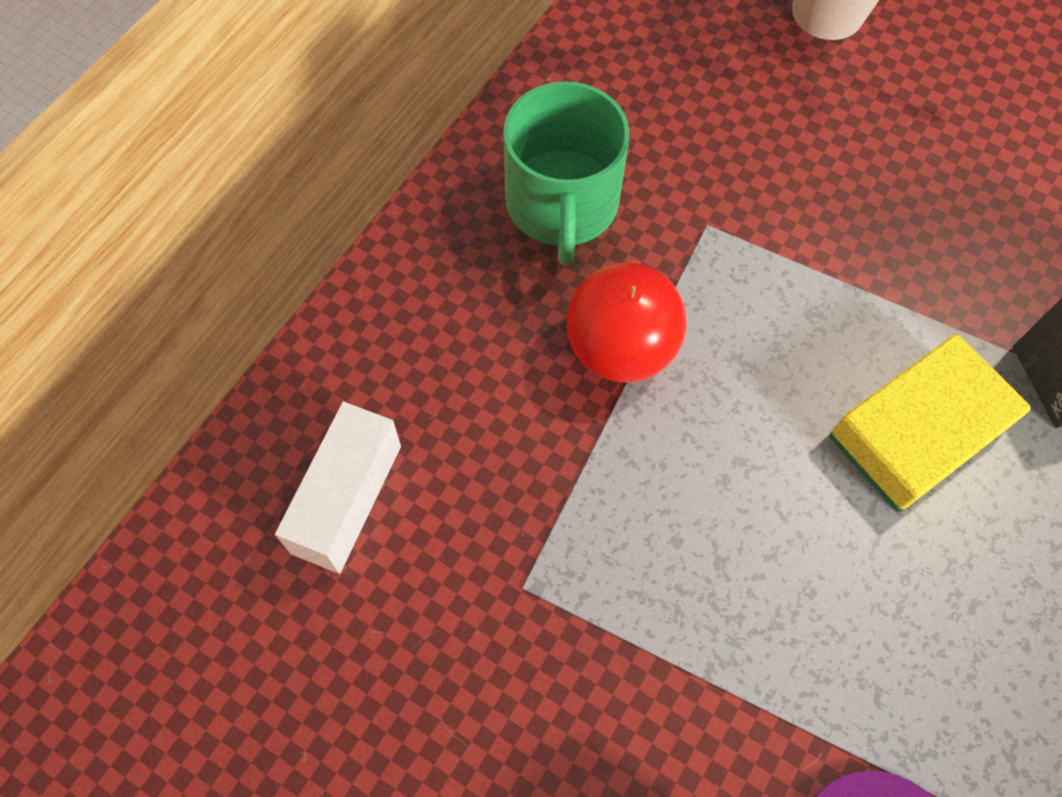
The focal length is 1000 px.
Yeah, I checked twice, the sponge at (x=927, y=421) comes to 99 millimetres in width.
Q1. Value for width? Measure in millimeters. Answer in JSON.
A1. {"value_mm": 99}

